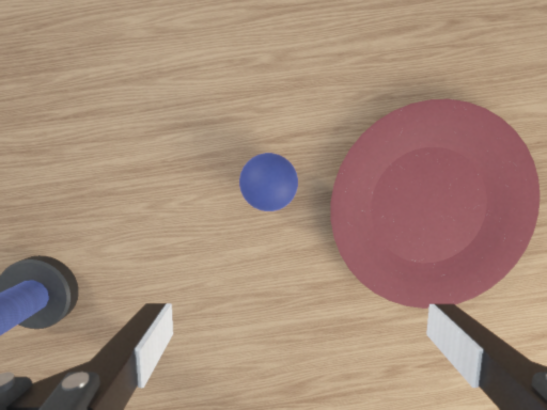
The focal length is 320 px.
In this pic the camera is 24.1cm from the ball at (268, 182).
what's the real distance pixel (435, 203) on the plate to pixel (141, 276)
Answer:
Approx. 28.4cm.
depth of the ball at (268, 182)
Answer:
24.1cm.
